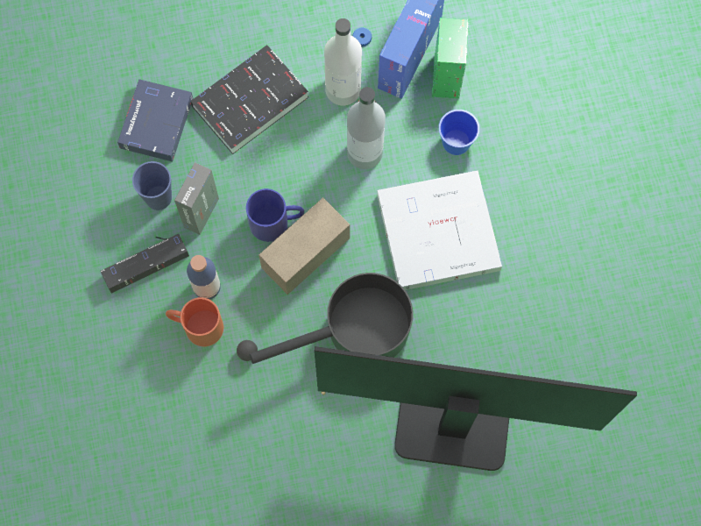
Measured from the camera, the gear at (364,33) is 3 metres away.
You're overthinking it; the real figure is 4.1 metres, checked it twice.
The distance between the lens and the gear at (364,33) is 4.1 metres.
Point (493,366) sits 3.8 metres from the camera.
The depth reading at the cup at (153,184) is 4 metres.
